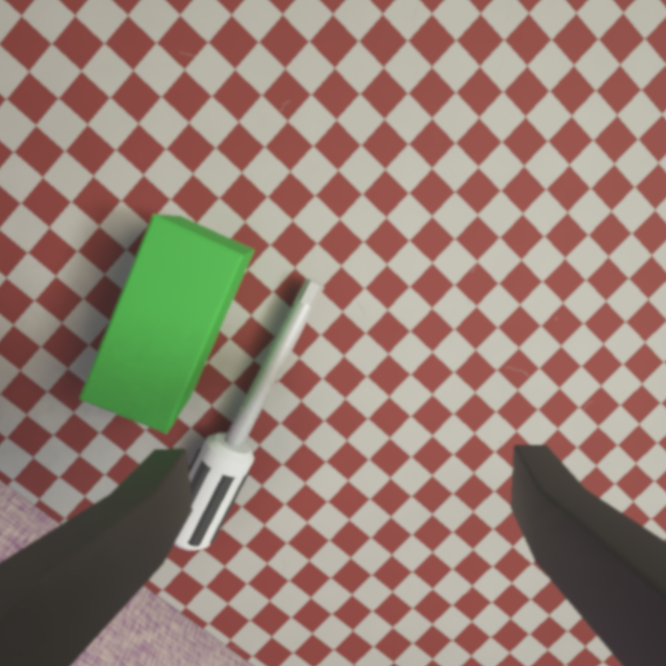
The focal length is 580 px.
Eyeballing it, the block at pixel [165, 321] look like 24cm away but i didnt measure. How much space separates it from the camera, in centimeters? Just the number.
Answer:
21
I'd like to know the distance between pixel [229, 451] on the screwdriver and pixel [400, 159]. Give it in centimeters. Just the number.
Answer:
15
